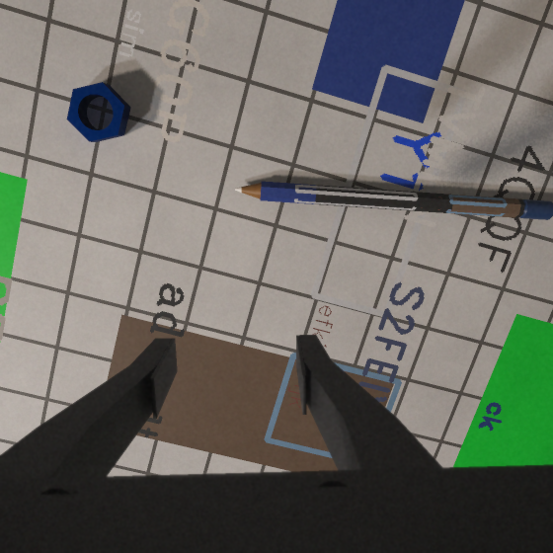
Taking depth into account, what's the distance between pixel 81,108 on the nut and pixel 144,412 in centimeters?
13 cm
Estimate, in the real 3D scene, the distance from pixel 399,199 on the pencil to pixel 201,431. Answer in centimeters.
13.5 cm
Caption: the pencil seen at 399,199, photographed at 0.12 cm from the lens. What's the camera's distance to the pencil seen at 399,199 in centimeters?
Roughly 20.6 cm. The 0.12 cm figure must have the wrong number or unit.
